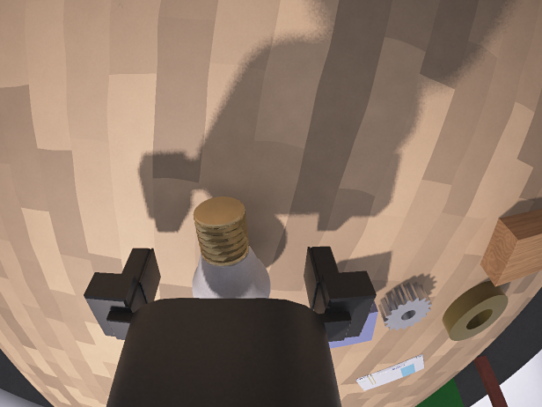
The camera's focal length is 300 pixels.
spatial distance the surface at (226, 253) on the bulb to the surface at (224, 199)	0.027 m.
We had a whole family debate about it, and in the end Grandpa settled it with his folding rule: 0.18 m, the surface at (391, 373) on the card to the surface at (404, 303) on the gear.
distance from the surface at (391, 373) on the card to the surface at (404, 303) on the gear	0.18 m.
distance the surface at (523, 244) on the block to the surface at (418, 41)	0.167 m.
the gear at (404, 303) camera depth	0.209 m.
